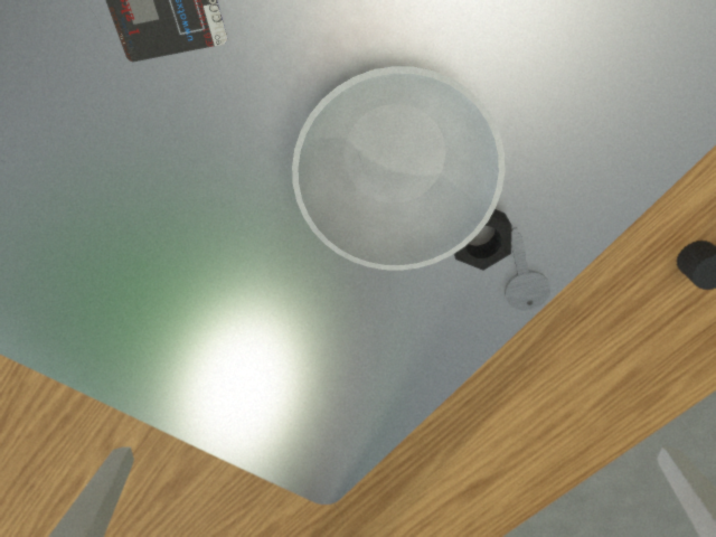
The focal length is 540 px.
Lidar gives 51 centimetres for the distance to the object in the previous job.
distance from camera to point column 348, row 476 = 43 centimetres
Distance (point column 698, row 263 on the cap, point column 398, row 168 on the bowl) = 18 centimetres
